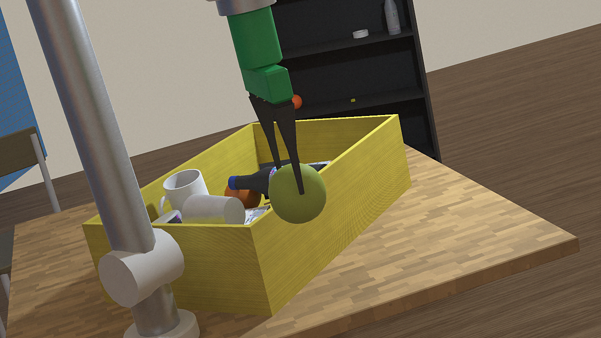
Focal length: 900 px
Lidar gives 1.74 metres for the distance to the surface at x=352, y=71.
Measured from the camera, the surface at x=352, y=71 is 1.74 metres away.
